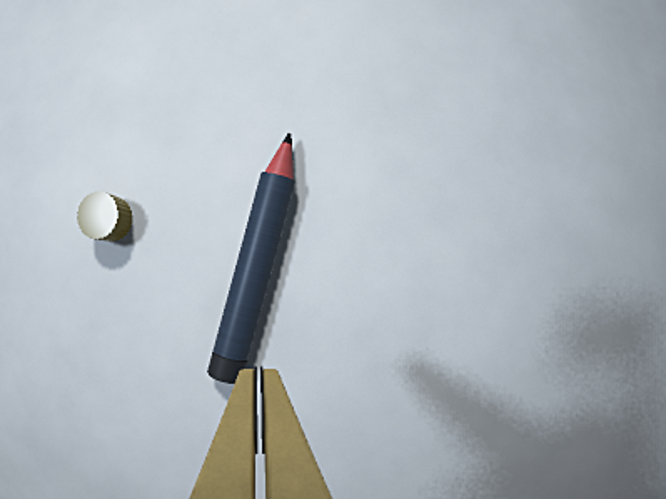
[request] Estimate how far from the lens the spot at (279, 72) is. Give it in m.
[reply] approx. 0.231 m
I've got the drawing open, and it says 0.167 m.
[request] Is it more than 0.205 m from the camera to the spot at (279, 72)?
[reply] nope
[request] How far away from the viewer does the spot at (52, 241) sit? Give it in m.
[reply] approx. 0.163 m
